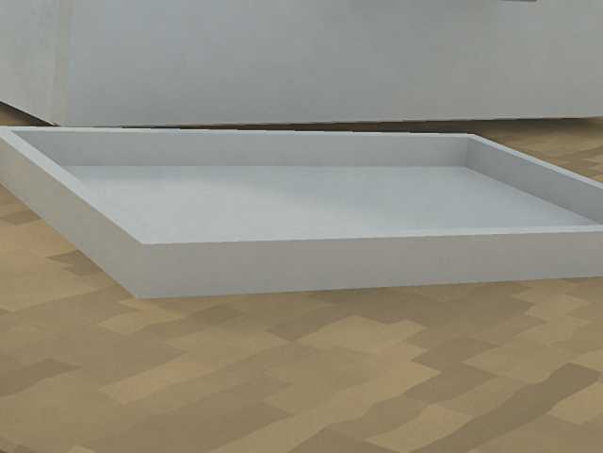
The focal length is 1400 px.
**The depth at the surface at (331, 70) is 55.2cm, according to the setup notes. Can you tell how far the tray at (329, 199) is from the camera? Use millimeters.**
454 mm

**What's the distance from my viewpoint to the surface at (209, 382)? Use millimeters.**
292 mm

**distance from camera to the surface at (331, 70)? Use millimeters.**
552 mm

